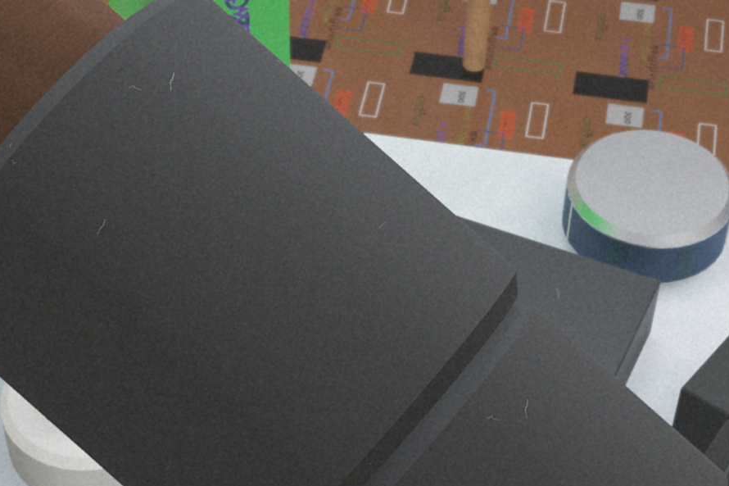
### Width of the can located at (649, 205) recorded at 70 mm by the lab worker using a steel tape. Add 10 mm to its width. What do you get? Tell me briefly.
Going by the figure you gave, it's 80 mm.

